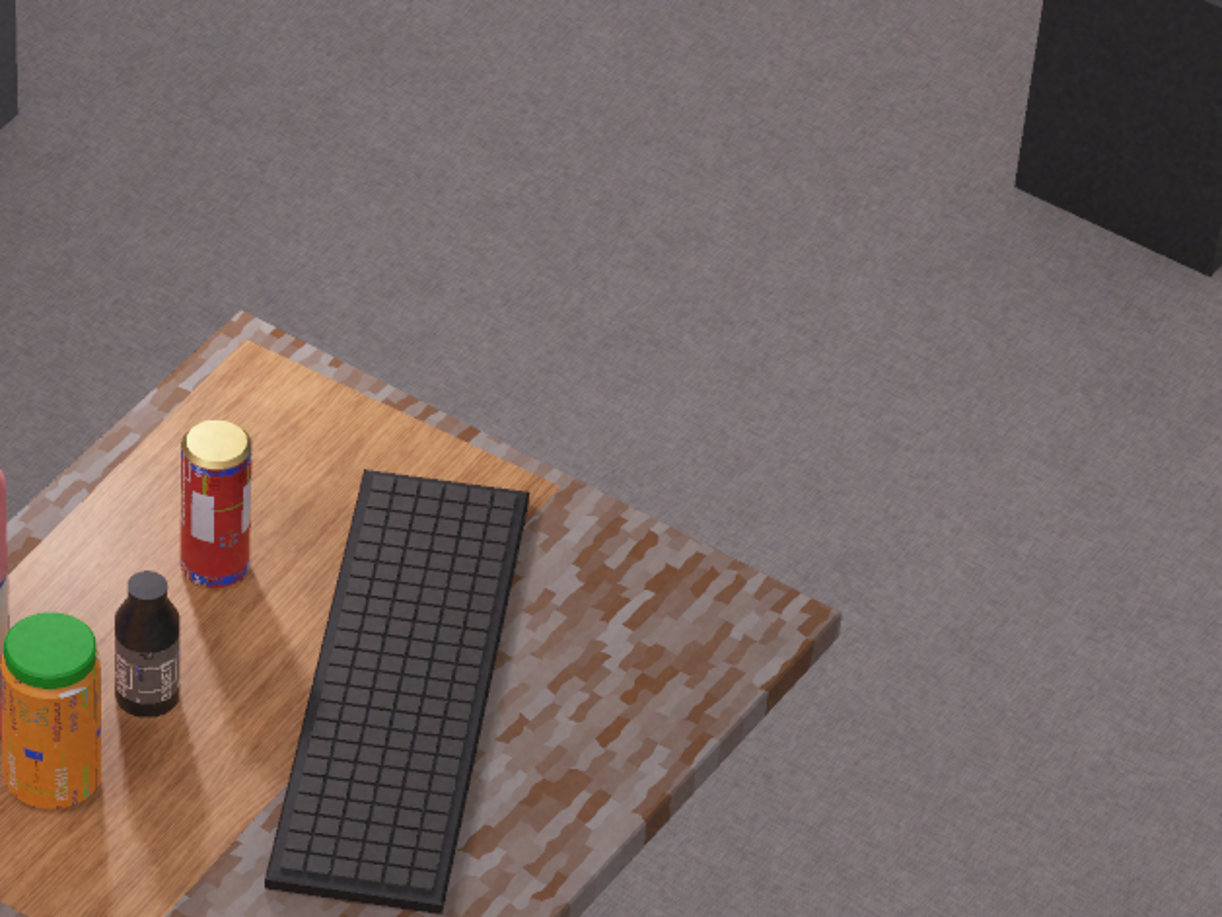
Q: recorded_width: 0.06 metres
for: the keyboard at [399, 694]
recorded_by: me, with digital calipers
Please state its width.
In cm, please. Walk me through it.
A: Real span = 6.0 cm (given)
Answer: 6.0 cm
